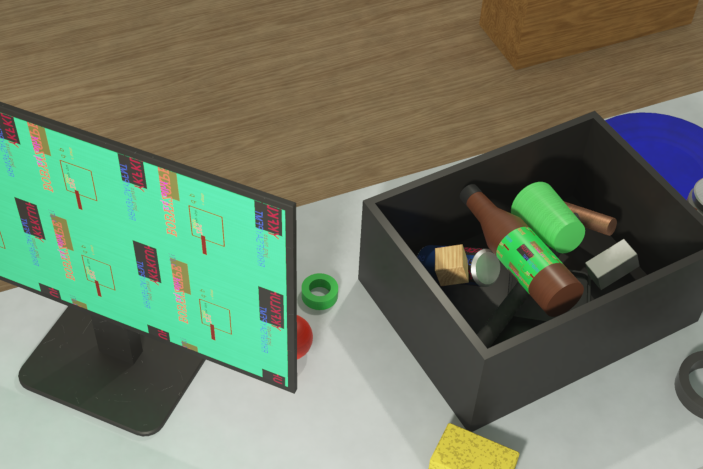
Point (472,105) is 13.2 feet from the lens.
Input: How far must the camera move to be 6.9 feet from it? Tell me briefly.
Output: Going by the figure you gave, it's 6.3 feet.
